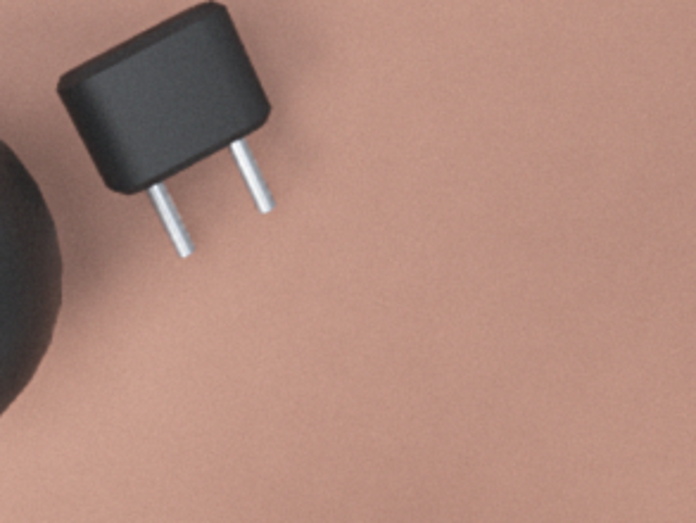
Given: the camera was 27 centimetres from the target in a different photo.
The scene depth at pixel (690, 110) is 28 centimetres.
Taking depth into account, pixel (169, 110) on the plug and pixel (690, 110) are 13.2 centimetres apart.
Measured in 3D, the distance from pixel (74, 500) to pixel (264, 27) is 11 centimetres.
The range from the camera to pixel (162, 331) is 24.2 centimetres.
